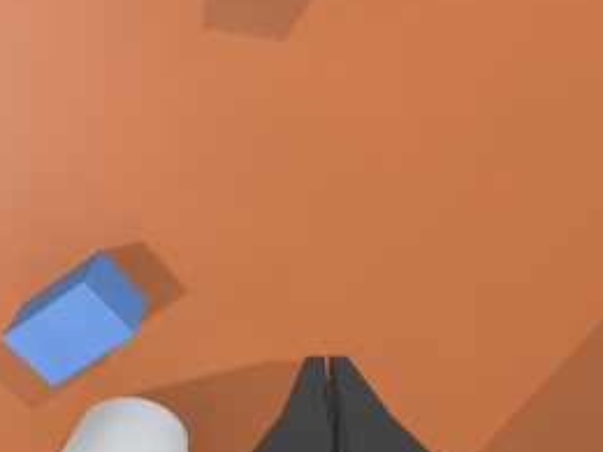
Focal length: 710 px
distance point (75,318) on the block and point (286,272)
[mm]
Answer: About 94mm
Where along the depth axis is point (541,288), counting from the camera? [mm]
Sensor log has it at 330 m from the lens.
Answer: Roughly 329mm. The 330 m figure must have the wrong number or unit.
